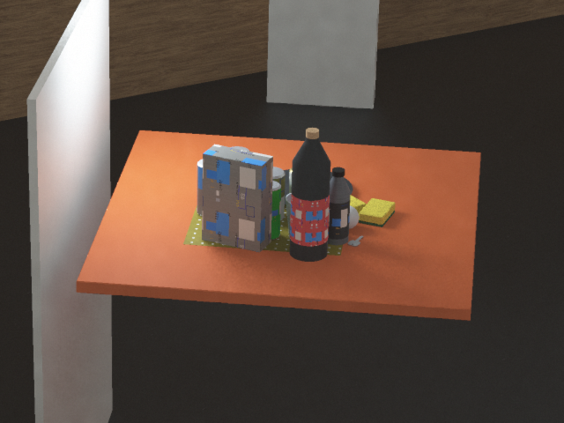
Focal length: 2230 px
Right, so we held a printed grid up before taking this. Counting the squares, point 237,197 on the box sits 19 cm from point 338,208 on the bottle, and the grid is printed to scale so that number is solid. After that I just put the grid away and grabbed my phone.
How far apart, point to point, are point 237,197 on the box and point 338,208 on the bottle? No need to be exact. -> 19 cm
